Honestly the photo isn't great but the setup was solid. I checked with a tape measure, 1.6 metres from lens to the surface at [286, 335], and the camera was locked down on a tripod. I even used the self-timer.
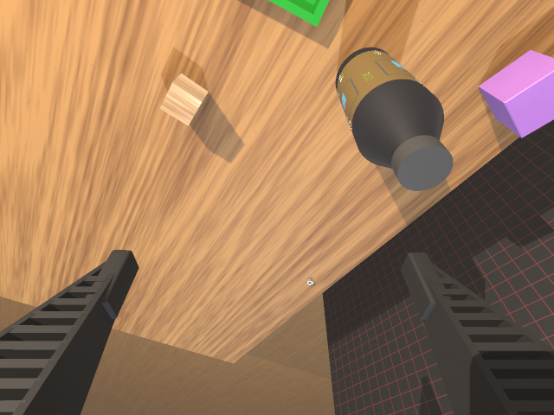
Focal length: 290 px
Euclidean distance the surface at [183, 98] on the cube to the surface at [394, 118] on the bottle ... 0.172 metres
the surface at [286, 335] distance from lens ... 1.6 metres
